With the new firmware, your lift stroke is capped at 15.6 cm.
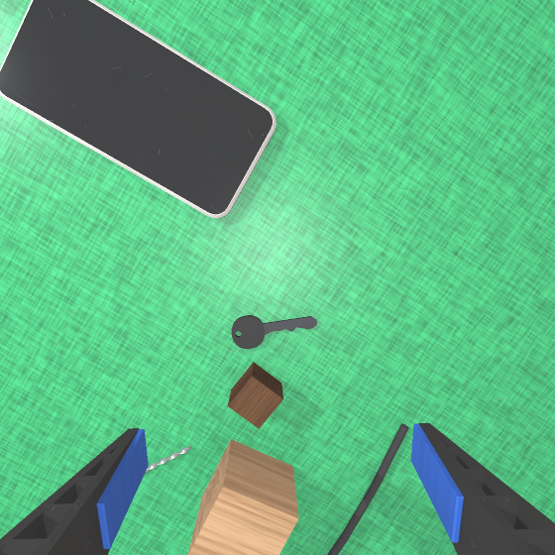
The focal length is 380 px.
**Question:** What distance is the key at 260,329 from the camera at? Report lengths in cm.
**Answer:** 23.2 cm.

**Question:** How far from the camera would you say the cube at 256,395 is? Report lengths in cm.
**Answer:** 21.7 cm.

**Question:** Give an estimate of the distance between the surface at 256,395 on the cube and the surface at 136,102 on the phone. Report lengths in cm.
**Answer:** 17.8 cm.

